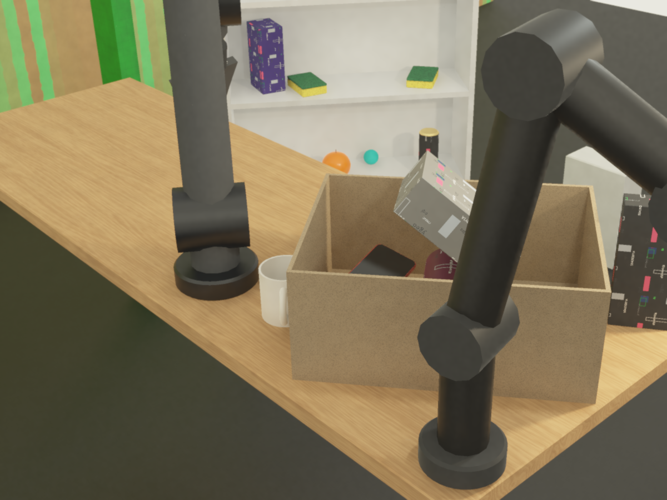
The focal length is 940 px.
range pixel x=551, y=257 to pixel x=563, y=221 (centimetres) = 6
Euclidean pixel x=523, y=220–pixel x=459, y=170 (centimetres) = 171
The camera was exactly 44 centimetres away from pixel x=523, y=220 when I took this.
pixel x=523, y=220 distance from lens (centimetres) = 44
